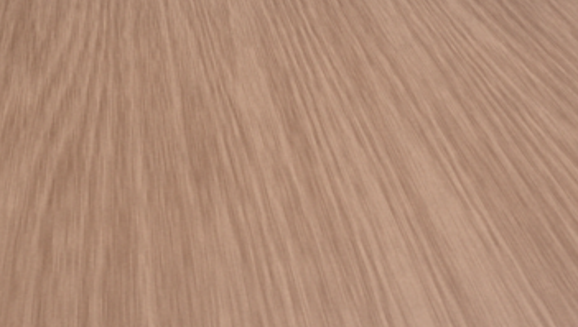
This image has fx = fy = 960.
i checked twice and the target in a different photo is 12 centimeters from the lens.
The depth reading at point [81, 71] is 42.2 centimeters.
